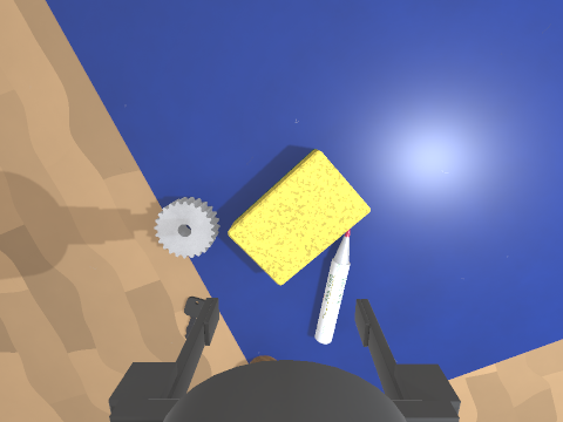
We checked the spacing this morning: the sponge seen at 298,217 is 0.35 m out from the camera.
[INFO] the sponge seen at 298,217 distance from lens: 0.35 m
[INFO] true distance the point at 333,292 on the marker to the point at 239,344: 0.163 m
